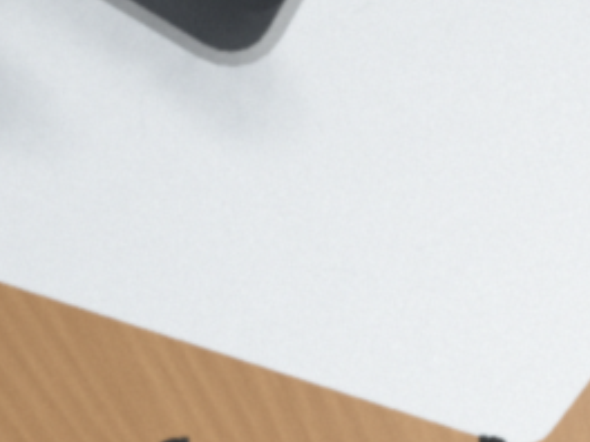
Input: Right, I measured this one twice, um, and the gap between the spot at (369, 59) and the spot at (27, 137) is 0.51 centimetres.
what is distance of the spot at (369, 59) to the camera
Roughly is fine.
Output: around 20 centimetres
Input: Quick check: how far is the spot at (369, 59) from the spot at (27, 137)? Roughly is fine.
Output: That 0.51 centimetres doesn't fit this picture. I'd estimate 11 centimetres.
